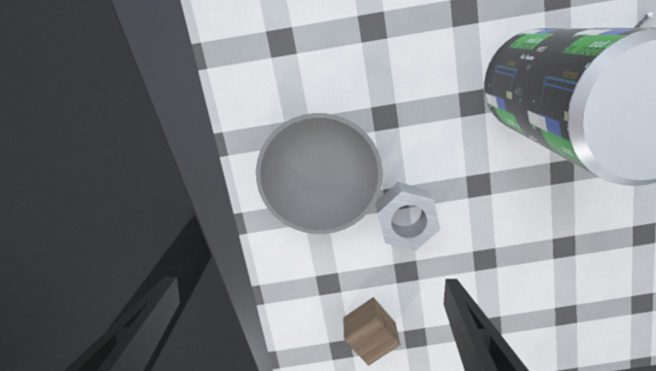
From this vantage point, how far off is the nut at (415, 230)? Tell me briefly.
The nut at (415, 230) is at a depth of 12.7 in.
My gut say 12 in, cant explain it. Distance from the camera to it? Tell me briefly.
The distance between the lens and the nut at (415, 230) is 12.7 in.
